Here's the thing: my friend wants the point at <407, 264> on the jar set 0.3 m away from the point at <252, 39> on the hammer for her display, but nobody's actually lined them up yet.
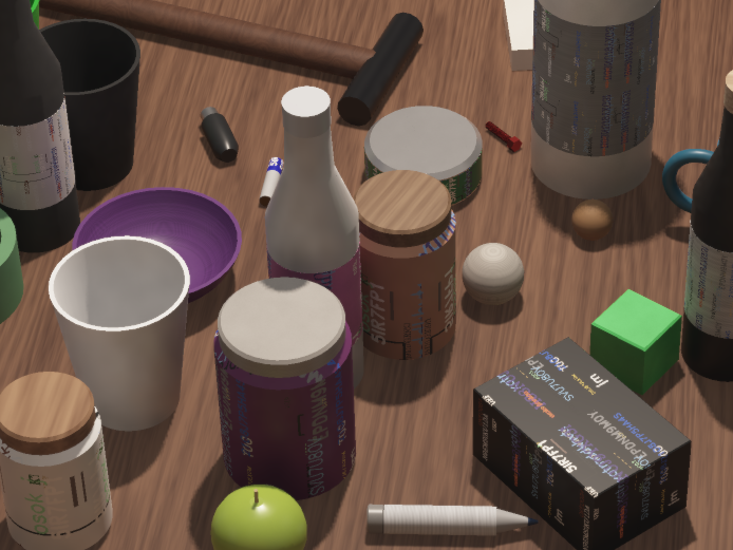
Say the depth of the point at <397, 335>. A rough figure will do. 1.8 m
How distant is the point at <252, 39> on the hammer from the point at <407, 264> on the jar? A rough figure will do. 0.4 m
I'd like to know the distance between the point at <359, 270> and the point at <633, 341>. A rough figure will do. 0.2 m
